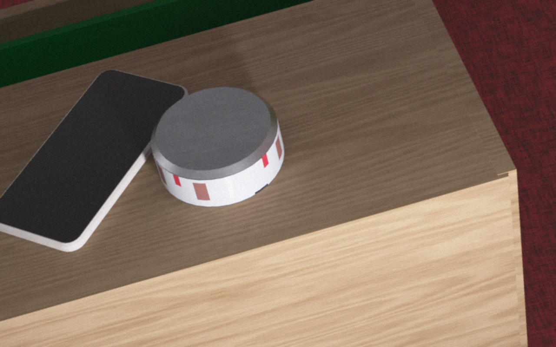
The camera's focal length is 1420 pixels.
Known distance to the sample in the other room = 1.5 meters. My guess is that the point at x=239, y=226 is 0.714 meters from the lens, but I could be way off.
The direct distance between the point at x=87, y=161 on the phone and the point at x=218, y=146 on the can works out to 0.105 meters.
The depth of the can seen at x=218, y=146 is 0.919 meters.
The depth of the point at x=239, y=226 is 0.916 meters.
